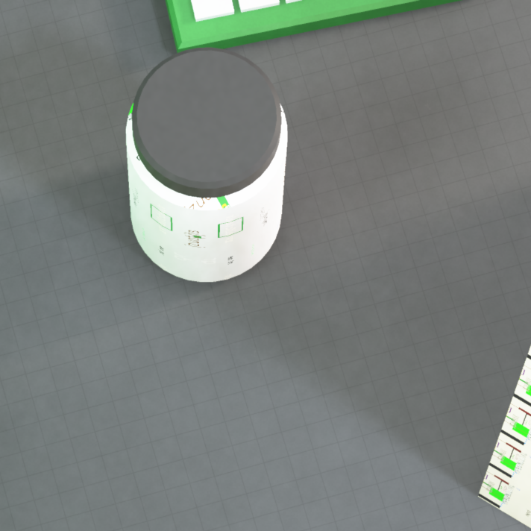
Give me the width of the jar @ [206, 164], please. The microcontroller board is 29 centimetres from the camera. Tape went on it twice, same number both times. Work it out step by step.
Depth ~ 124.8 cm
Endpoints: (127, 164), (284, 164)
Span in pixels = 284 - 127 = 157 px
Focal length ~ 3300 px
Real span = depth * span in pixels / focal length = 124.8 * 157 / 3300 = 5.9 cm
